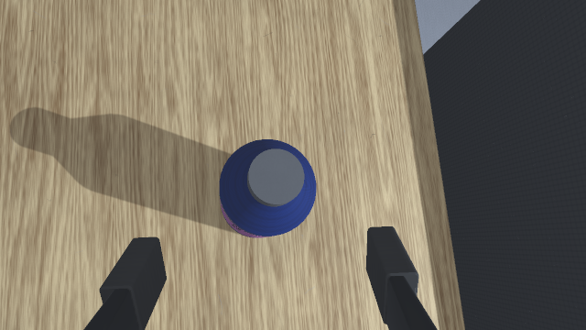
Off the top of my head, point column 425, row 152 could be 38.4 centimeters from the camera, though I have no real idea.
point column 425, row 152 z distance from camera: 36.3 centimeters.
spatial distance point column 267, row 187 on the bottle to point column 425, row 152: 21.2 centimeters.
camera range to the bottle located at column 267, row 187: 20.4 centimeters.
